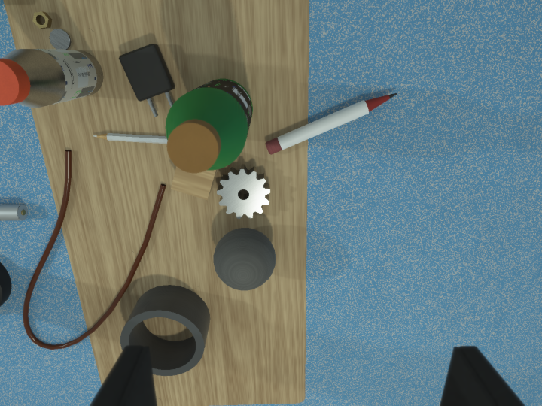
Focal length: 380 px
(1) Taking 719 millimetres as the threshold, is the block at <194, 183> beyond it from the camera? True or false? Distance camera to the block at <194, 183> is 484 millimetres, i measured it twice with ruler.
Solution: False.
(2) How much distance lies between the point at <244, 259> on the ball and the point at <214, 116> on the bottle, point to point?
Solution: I get 226 millimetres.
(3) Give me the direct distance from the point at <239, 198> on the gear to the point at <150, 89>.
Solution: It comes to 179 millimetres.
